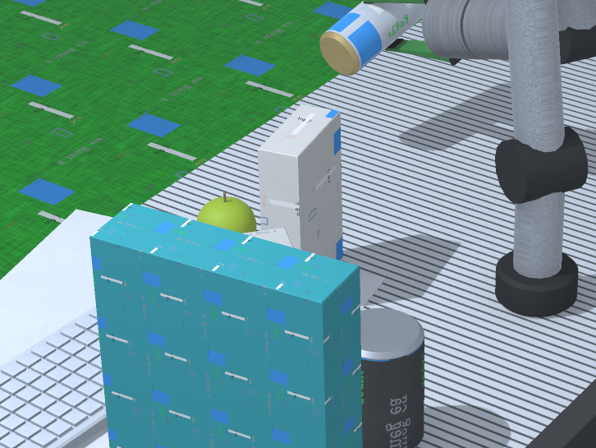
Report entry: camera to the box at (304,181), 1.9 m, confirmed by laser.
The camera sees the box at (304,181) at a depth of 1.9 m.
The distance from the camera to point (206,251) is 1.5 m.
